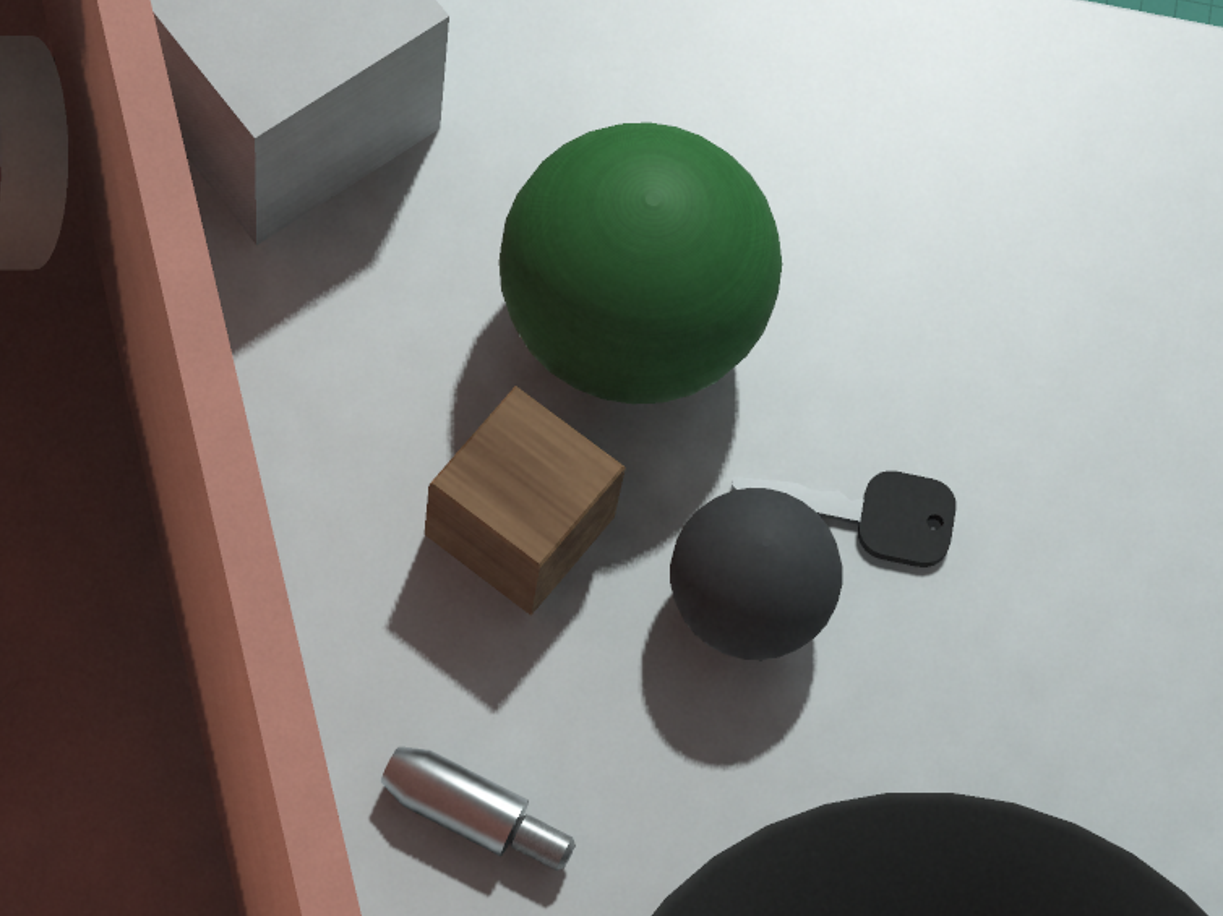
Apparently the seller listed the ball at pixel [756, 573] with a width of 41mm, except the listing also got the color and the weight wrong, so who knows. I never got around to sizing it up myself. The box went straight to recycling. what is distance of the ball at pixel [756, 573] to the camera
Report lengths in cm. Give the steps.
Actual size ~ 3.9 cm
Opposite edges: (670, 573), (841, 573)
Size in the image = 841 - 670 = 171 px
Focal length ~ 3560 px
Distance from the camera = focal length * actual size / size in the image = 3560 * 3.9 / 171 = 81.2 cm
